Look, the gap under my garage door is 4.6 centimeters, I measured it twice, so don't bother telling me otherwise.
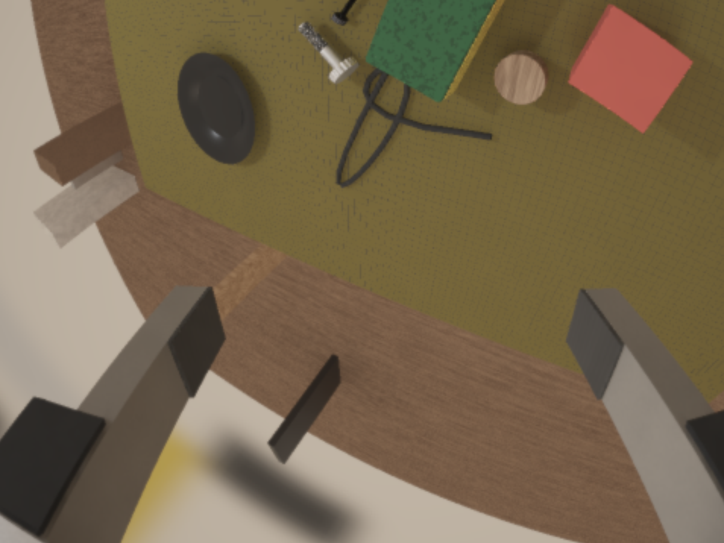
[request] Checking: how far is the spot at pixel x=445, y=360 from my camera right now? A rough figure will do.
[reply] 210 centimeters.
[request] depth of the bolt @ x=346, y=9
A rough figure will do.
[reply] 28 centimeters.
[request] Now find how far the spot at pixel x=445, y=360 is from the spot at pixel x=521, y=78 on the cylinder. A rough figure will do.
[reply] 200 centimeters.
